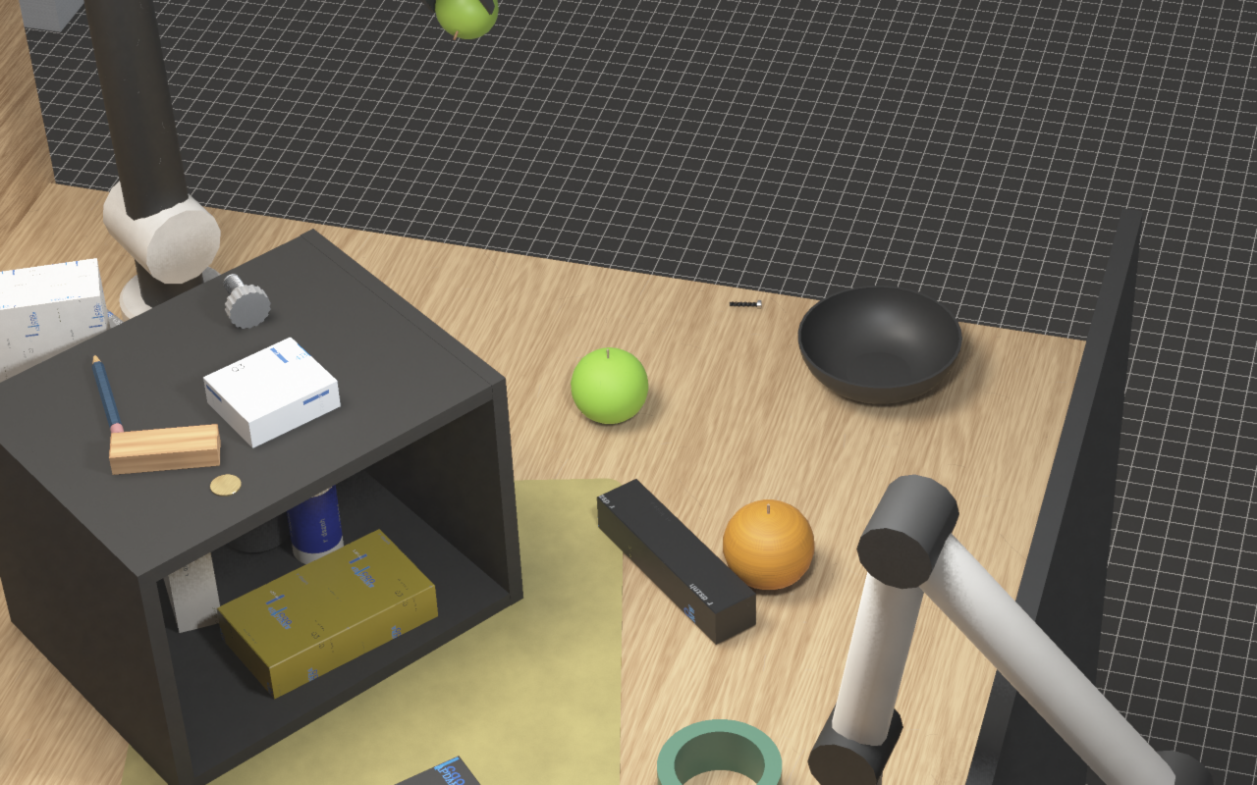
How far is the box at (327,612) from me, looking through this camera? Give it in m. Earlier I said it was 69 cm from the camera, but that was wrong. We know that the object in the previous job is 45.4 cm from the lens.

2.53 m from the camera.

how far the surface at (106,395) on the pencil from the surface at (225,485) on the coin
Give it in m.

roughly 0.16 m

